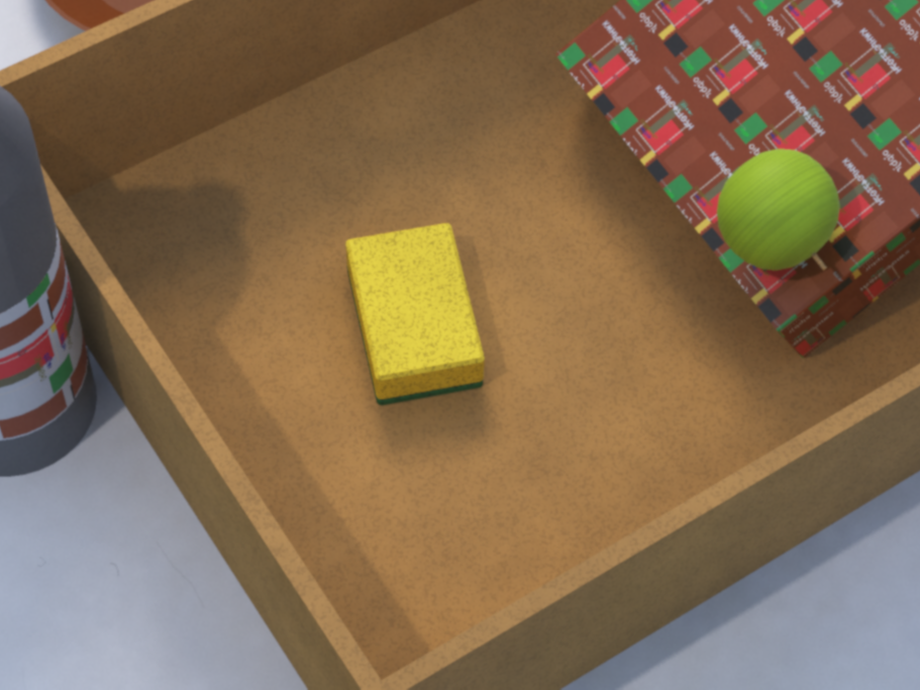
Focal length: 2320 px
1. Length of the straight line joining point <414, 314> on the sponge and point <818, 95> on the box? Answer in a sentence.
That's roughly 0.8ft.
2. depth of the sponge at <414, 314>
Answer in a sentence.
It's 4ft away.
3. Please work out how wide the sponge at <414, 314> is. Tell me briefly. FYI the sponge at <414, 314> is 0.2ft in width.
Based on your figure, 0.2ft.
